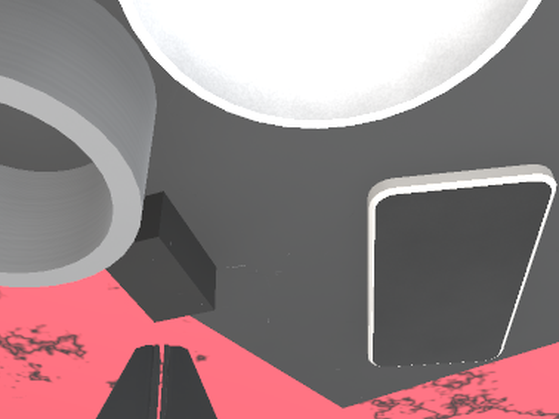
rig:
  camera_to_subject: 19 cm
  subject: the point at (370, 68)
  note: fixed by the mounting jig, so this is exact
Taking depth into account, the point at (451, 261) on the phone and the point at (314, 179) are 7 cm apart.
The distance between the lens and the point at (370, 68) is 19 cm.
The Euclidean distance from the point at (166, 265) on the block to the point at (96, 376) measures 16 cm.
